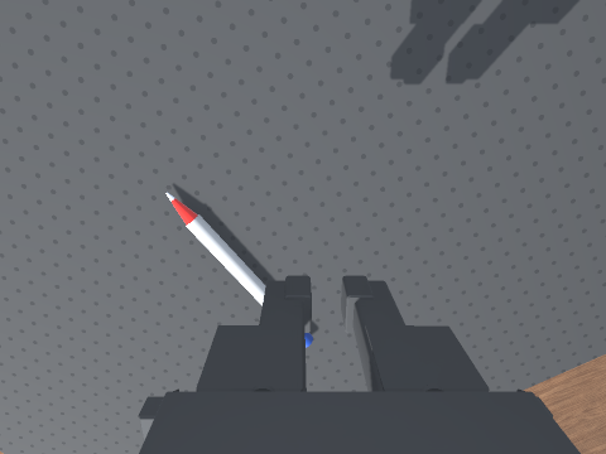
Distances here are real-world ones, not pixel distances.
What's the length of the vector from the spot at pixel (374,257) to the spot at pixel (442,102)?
Around 9.9 centimeters, point to point.

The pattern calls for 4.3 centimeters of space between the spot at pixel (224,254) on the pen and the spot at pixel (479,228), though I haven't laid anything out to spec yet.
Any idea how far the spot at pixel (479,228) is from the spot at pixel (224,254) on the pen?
They're about 15.8 centimeters apart.

